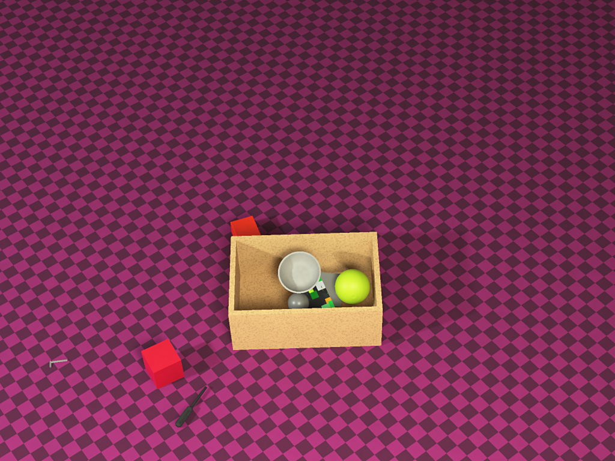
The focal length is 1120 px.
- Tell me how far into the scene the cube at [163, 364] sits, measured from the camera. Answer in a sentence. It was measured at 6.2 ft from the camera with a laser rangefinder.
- Relative to the camera, the cube at [163, 364] sits at a depth of 6.2 ft.
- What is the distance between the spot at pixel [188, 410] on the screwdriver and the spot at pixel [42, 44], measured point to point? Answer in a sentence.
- Measured in 3D, the distance from the spot at pixel [188, 410] on the screwdriver to the spot at pixel [42, 44] is 3.4 ft.
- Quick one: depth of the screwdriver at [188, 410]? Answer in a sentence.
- The distance from the camera to the screwdriver at [188, 410] is 6.1 ft.
